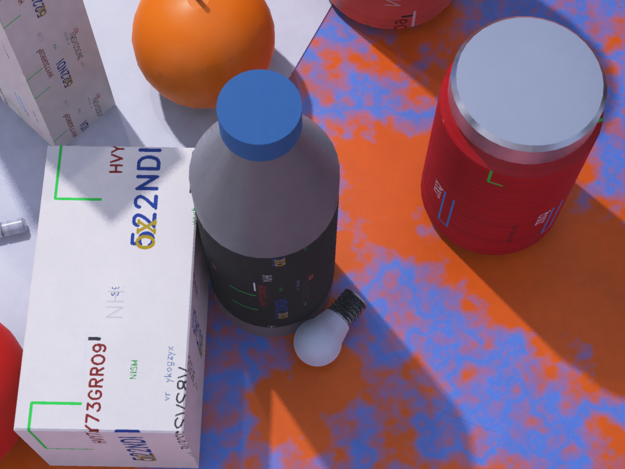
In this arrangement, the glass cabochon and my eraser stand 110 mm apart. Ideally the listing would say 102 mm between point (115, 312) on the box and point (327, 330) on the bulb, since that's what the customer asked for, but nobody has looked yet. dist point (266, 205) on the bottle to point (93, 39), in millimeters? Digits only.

162

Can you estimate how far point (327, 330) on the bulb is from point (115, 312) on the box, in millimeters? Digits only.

103

